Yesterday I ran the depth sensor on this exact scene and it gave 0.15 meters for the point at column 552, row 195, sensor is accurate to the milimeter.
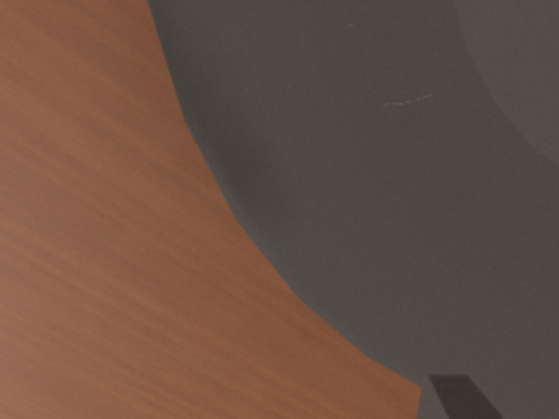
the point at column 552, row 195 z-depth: 0.15 meters
